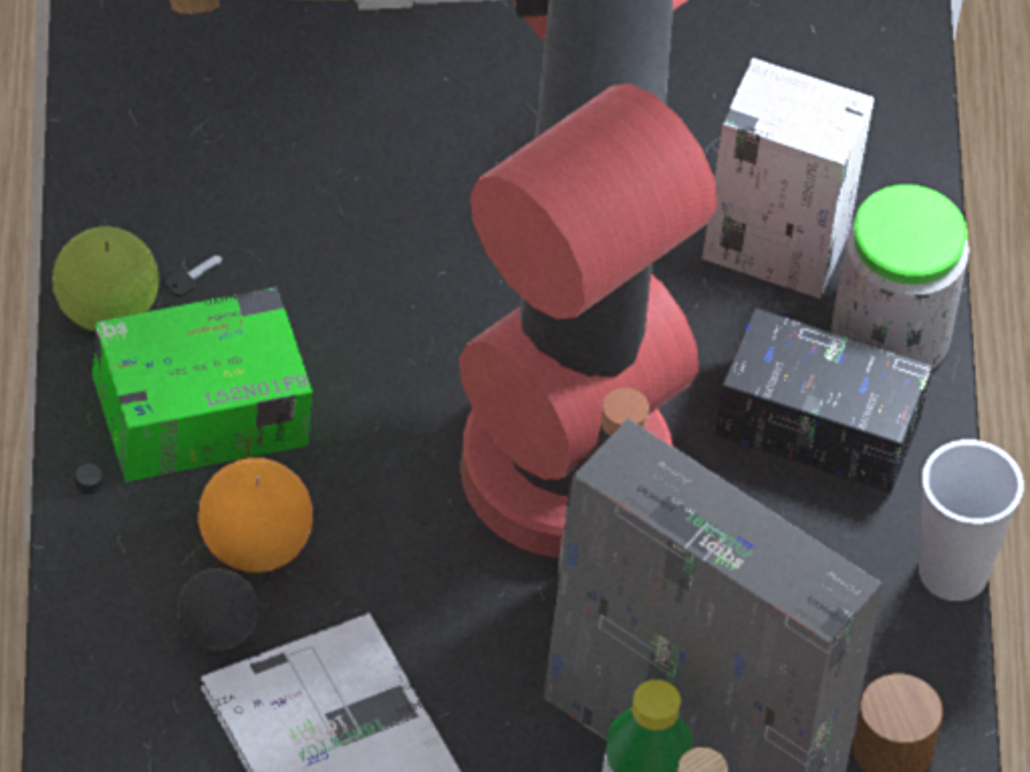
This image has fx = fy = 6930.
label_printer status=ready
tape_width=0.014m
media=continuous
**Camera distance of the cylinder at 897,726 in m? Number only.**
4.59

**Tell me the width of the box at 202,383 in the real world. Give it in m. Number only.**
0.14

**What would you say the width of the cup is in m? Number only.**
0.06

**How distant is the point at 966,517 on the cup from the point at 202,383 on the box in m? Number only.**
0.53

